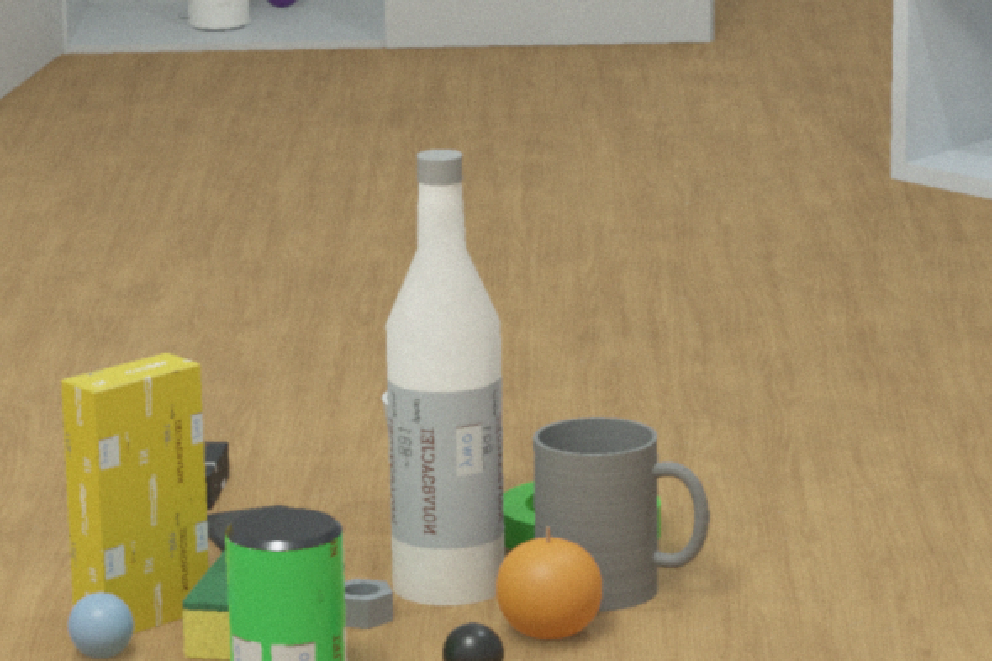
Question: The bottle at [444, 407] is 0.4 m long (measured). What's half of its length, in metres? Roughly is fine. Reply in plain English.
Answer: That would be 0.2 m.

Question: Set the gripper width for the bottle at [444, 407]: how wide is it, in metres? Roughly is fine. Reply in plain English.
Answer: The physical width of the bottle at [444, 407] comes out to 0.1 m.

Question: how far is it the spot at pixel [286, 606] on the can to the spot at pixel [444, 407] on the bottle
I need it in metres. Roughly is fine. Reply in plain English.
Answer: The spot at pixel [286, 606] on the can and the spot at pixel [444, 407] on the bottle are 0.3 m apart.

